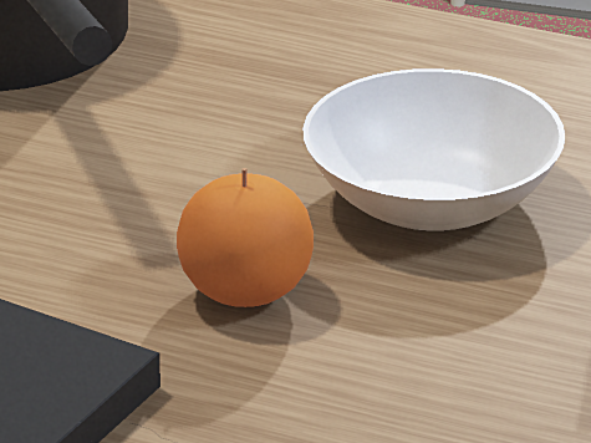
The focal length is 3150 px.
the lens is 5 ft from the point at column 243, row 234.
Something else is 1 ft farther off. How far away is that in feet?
6 ft

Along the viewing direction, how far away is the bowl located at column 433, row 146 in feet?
6 ft

